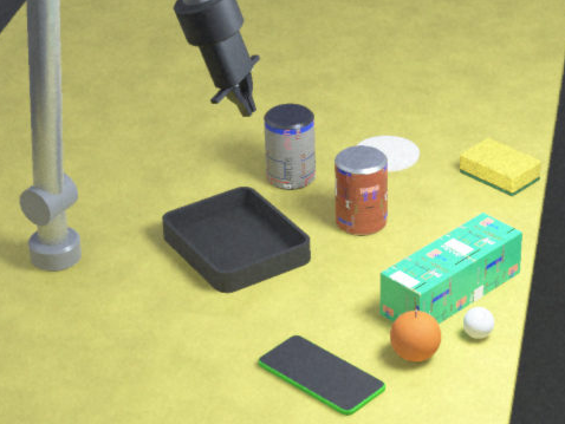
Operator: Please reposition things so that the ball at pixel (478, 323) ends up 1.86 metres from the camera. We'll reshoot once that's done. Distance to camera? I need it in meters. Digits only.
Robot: 2.1
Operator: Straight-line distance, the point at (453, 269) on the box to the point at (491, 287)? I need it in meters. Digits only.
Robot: 0.09
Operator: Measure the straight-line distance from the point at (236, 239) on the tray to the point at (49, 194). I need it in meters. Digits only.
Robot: 0.28
